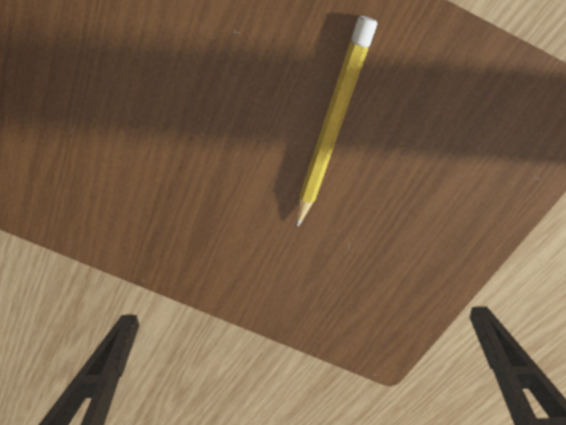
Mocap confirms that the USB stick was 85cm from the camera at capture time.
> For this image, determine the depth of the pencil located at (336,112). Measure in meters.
0.297 m
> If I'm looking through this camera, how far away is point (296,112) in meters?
0.311 m
